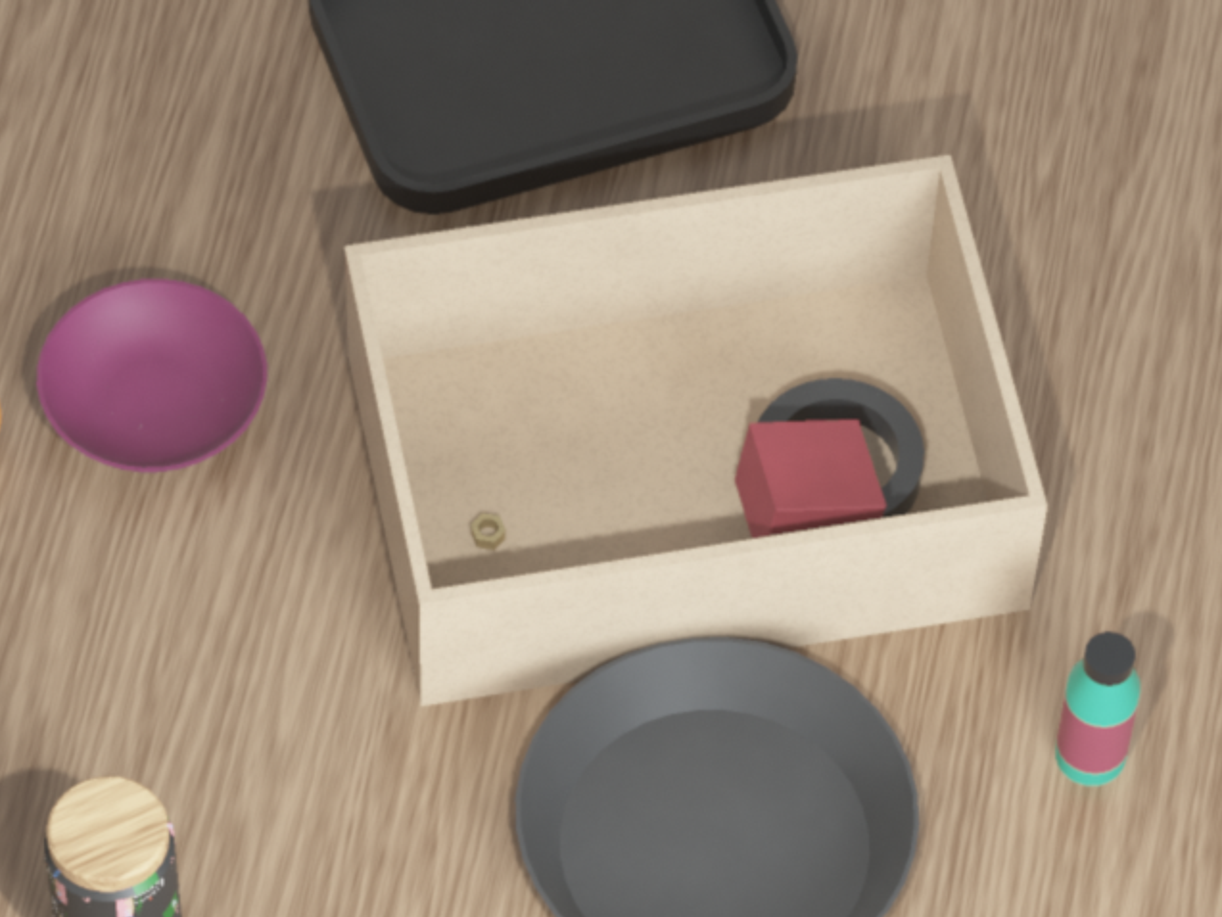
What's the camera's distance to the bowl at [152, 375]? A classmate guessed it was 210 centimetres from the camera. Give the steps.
Real size ≈ 14.3 cm
Endpoints: (37, 375), (265, 375)
Apparent size = 265 − 37 = 228 px
Focal length ≈ 5650 px
Distance from the camera = focal length × real size ÷ apparent size = 5650 × 14.3 ÷ 228 = 354.4 cm
